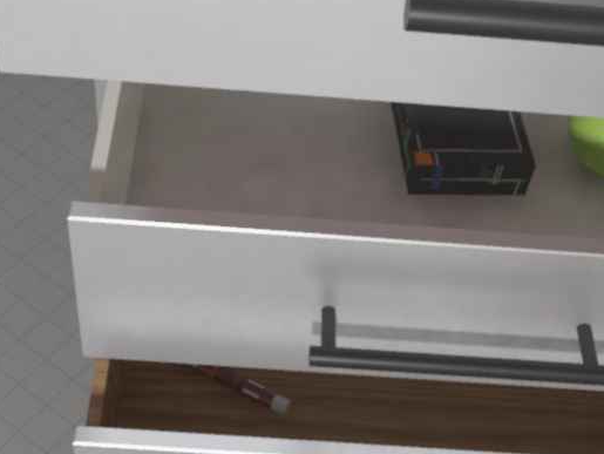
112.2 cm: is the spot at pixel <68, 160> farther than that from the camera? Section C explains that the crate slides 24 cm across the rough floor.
No.
